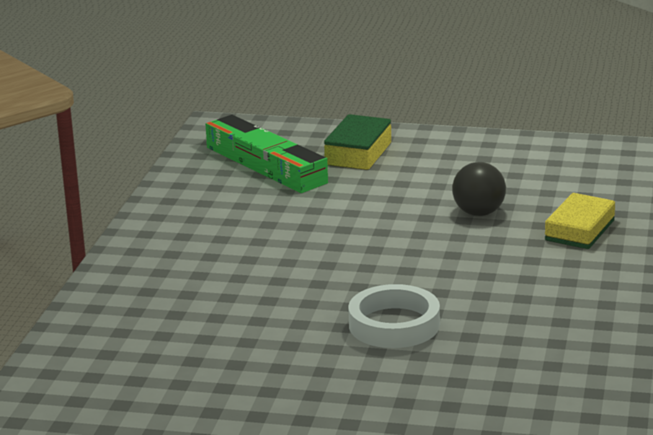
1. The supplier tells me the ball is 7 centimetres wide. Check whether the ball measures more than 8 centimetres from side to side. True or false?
false
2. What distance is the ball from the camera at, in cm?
225 centimetres
